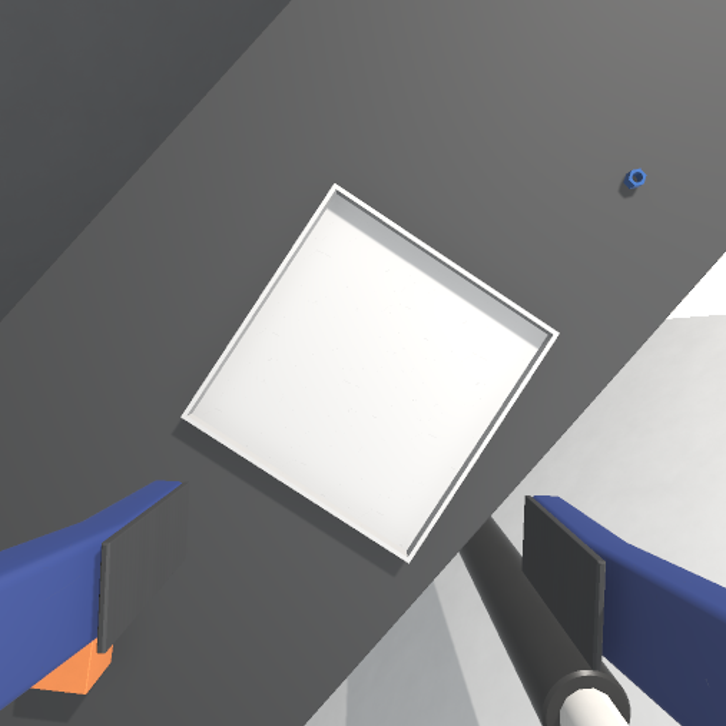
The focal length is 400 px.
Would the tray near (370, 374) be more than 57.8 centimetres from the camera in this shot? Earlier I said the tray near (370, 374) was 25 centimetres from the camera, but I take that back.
no

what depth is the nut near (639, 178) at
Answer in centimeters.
39.7 centimetres

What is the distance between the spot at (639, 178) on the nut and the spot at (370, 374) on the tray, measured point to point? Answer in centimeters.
33.9 centimetres

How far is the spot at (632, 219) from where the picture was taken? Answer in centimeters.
40.2 centimetres

